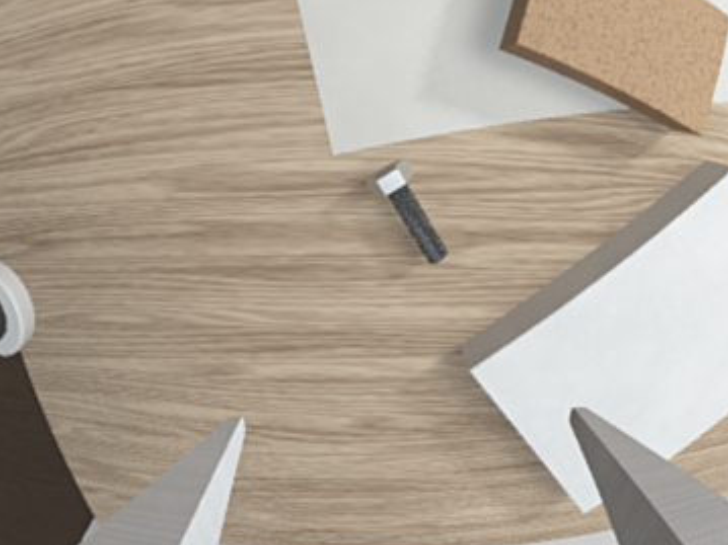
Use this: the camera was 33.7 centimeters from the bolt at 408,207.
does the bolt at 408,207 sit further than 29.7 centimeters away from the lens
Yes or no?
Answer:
yes
